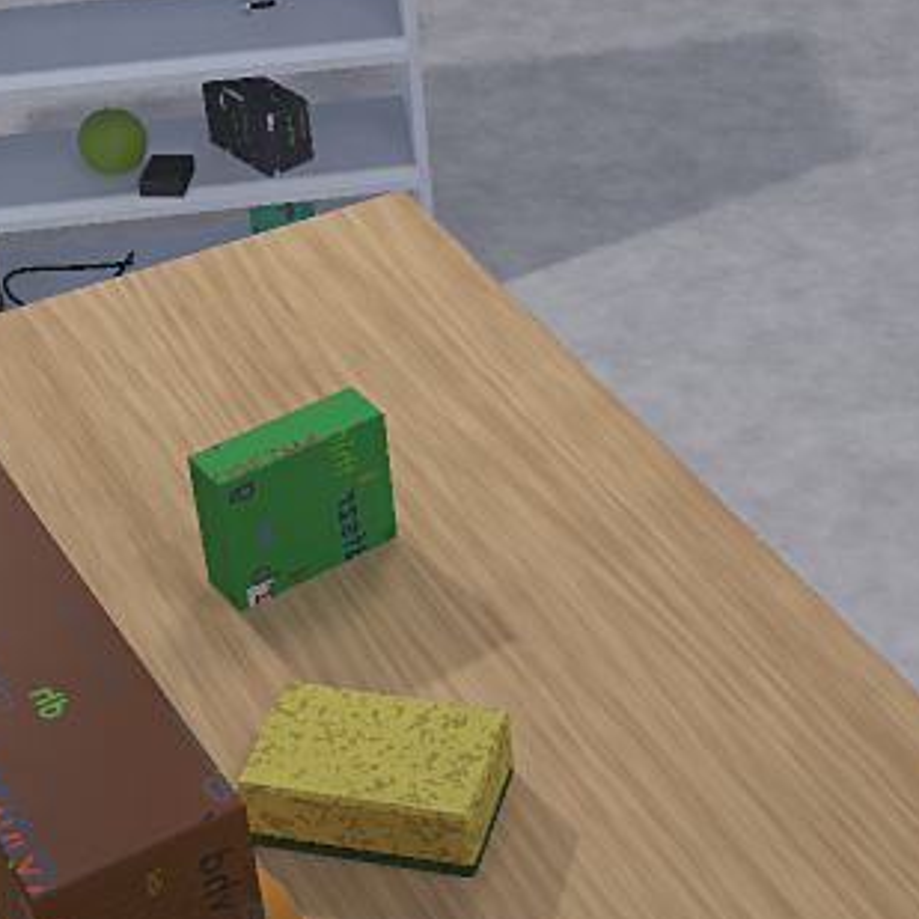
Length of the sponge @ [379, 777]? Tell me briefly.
The span of the sponge @ [379, 777] along its longest direction is 10.1 cm.
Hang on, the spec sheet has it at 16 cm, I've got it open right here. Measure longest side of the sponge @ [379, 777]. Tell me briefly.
The true length of the sponge @ [379, 777], not its pixel size, is 16 cm.
